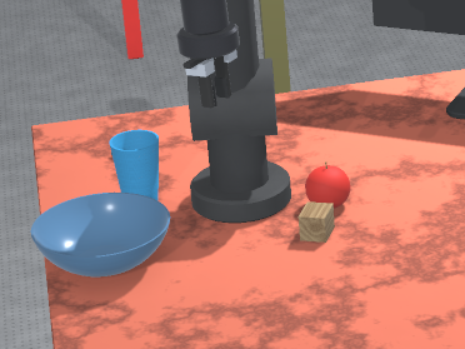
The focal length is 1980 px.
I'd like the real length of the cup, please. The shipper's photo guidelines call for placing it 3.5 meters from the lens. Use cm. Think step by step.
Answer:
Depth ≈ 285.7 cm
Edges: (133, 130), (133, 193)
Apparent span = 193 - 130 = 63 px
Real span = depth × apparent span / focal length = 285.7 × 63 / 1980 = 9.1 cm
